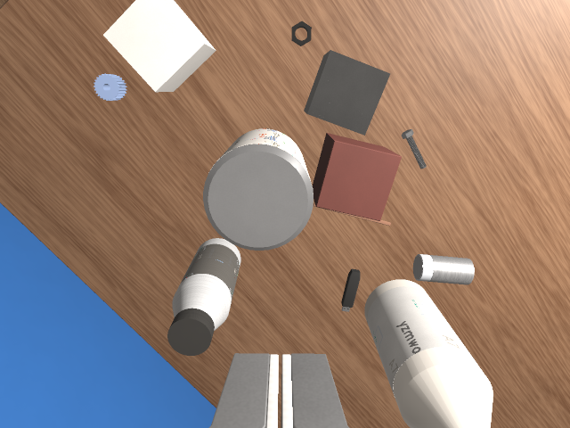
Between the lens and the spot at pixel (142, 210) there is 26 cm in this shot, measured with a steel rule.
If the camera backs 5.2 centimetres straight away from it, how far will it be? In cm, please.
31.2 centimetres

